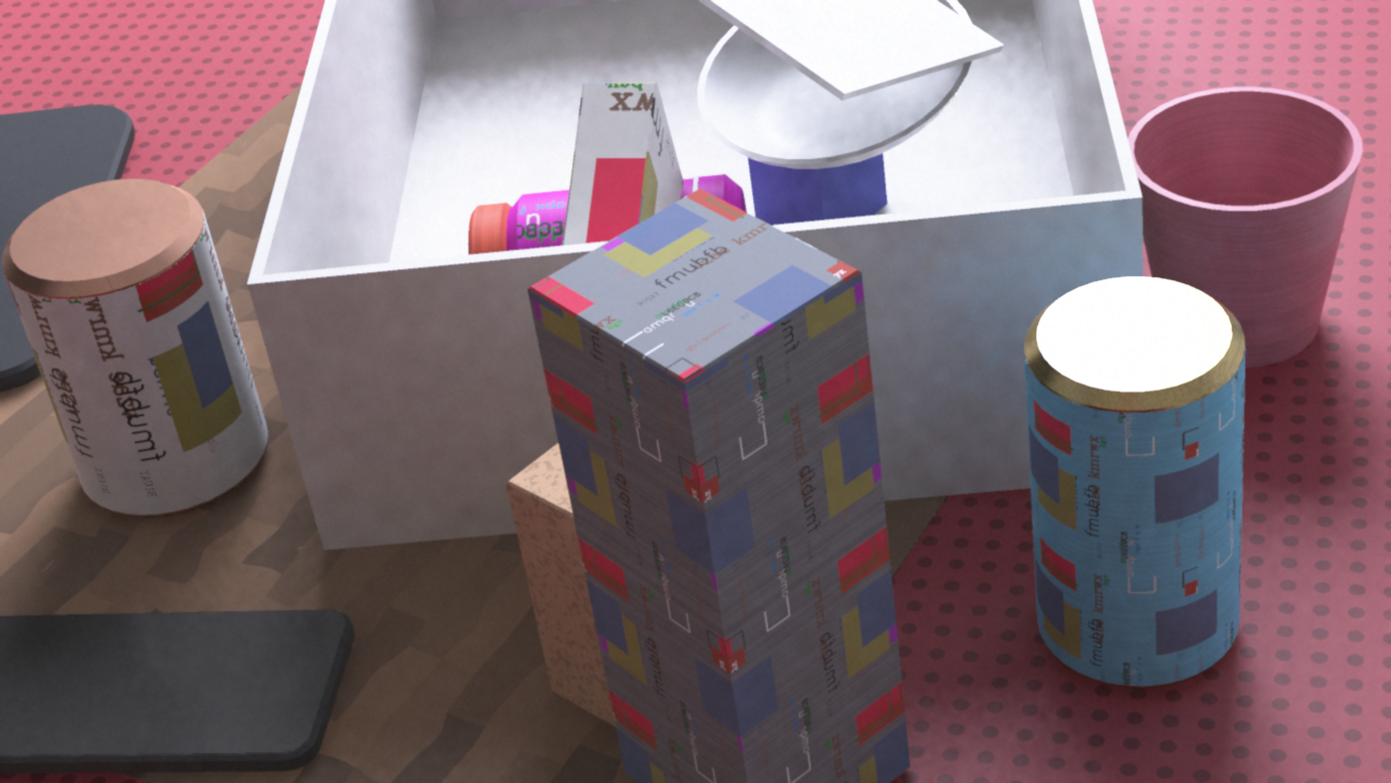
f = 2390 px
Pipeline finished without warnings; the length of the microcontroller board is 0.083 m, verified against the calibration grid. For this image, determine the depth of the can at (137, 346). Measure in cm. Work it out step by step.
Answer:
True size ≈ 12.7 cm
Endpoints: (84, 187), (199, 507)
Size in the image = sqrt((199 - 84)^2 + (507 - 187)^2) = 340 px
Depth = focal length * true size / size in the image = 2390 * 12.7 / 340 = 89.3 cm
